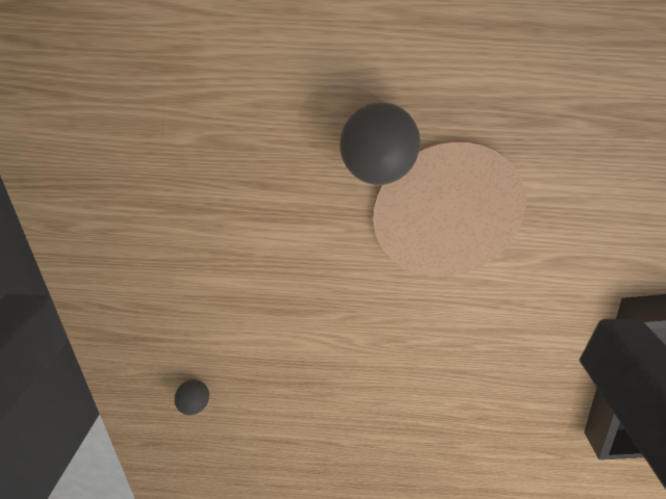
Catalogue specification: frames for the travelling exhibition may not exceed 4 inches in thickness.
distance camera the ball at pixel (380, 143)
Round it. 7 inches
